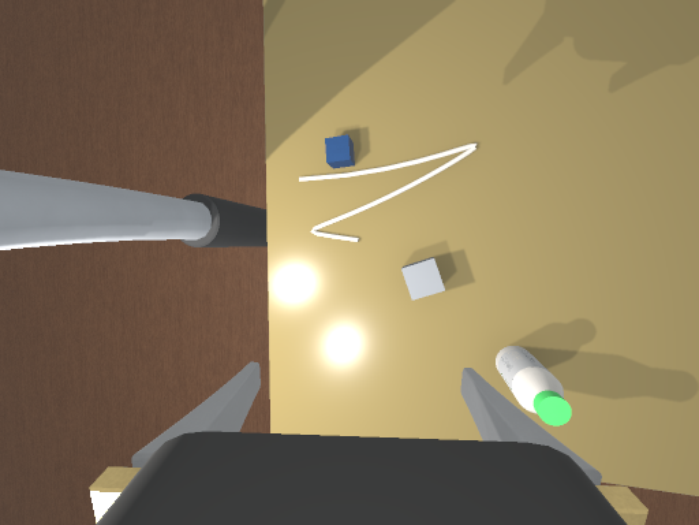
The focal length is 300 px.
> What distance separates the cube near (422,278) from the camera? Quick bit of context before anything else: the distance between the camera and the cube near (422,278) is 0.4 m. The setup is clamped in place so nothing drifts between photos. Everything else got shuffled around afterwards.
0.4 m
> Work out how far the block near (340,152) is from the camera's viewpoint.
0.43 m
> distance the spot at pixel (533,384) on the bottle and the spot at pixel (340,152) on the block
0.37 m
